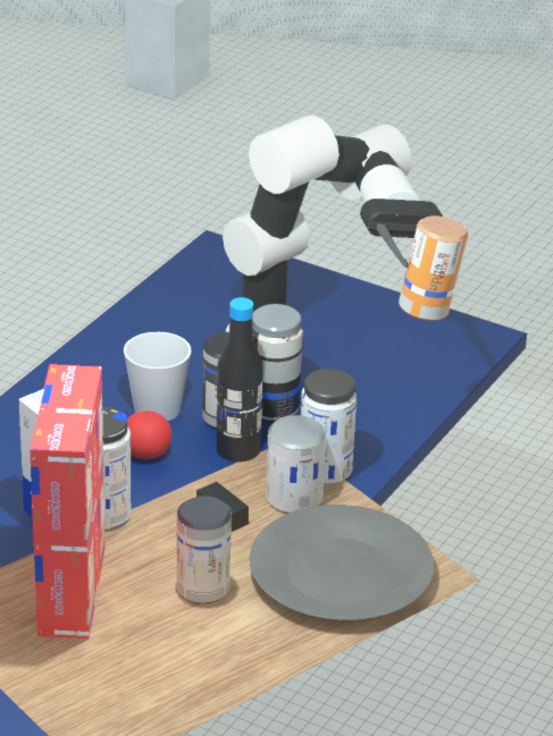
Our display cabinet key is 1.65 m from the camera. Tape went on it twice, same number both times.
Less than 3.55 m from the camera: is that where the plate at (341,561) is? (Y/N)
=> Y
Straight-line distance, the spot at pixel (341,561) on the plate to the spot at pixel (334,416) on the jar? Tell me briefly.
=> Approximately 0.2 m.
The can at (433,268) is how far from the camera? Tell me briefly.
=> 2.87 m or so.
